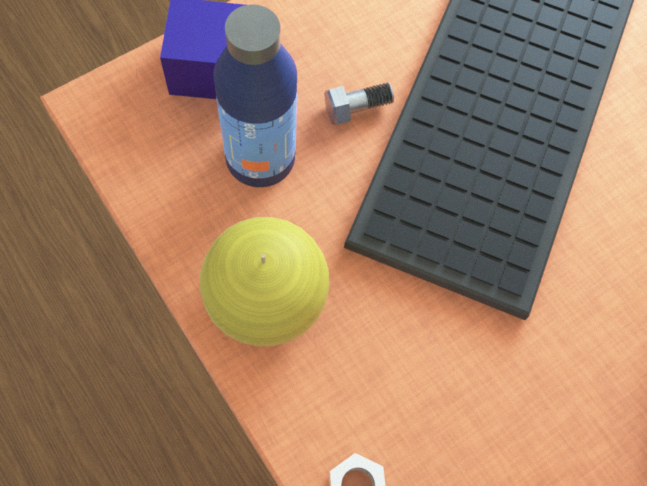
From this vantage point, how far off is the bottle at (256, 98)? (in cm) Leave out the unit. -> 47.9
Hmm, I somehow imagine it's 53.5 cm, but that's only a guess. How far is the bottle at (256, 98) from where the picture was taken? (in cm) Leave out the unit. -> 47.9
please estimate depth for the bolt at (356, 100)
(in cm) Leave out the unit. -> 59
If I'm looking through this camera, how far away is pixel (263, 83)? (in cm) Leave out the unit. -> 47.2
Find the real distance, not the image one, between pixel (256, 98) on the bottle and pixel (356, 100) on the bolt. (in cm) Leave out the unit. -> 12.8
